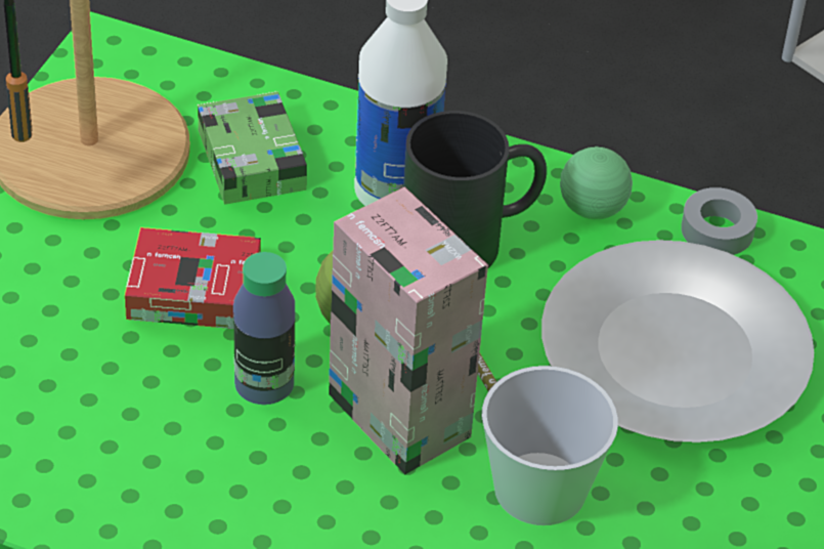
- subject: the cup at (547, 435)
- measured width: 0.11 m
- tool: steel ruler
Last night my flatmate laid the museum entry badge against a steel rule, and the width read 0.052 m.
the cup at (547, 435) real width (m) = 0.11
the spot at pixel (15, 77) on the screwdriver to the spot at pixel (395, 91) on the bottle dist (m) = 0.35
